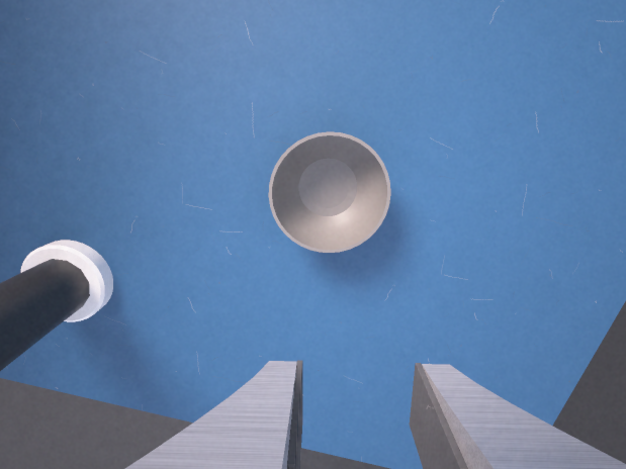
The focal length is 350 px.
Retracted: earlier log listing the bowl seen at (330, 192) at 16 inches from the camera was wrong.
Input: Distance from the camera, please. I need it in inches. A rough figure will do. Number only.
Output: 14
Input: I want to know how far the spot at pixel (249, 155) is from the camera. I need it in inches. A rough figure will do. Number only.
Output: 14
